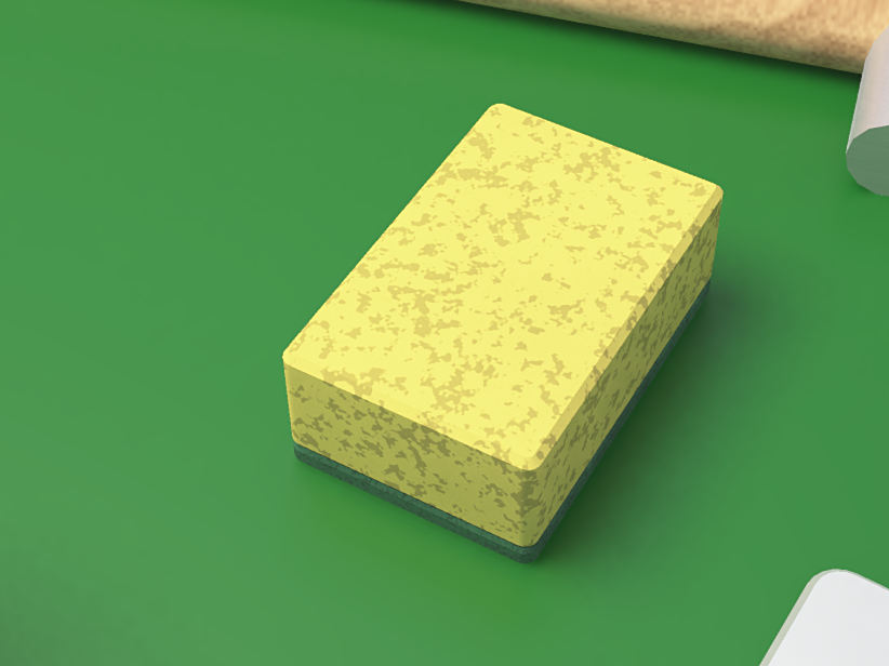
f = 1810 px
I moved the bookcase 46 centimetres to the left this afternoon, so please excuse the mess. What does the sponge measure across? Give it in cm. Something like 7.7 centimetres.
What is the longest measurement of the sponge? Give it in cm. 11 centimetres end to end.
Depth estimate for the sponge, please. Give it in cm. Roughly 42.9 centimetres from the viewpoint.
